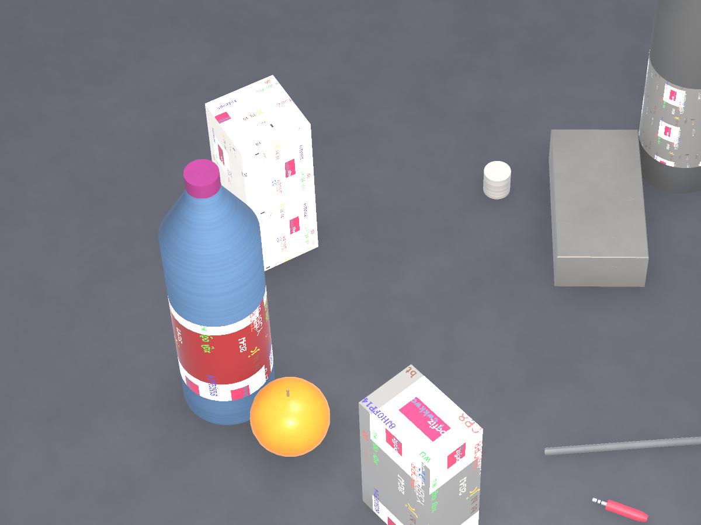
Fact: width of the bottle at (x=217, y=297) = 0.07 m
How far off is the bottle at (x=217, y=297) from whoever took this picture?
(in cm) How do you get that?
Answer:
Actual span: about 7.0 cm (given)
Opposite edges: (168, 299), (265, 284)
Span in pixels = sqrt((265 - 168)^2 + (299 - 284)^2) = 98 px
Focal length: about 1950 px
Depth = focal length * actual span / span in pixels = 1950 * 7.0 / 98 = 139.3 cm
